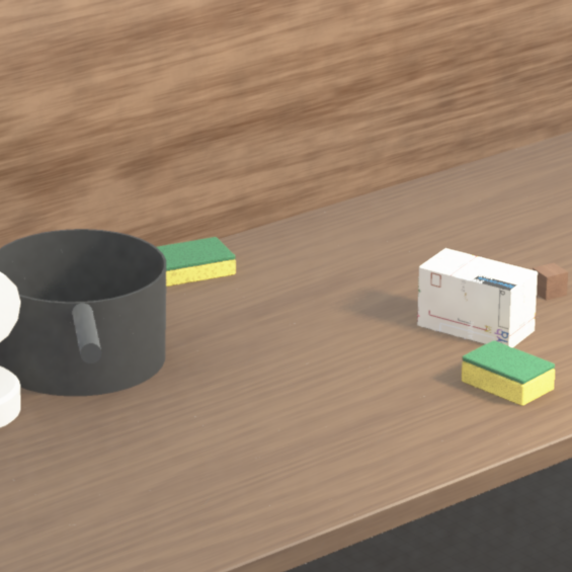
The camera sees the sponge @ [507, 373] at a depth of 10.2ft.
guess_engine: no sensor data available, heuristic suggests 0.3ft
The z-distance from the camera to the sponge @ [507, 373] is 10.2ft.
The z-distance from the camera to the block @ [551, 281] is 11ft.
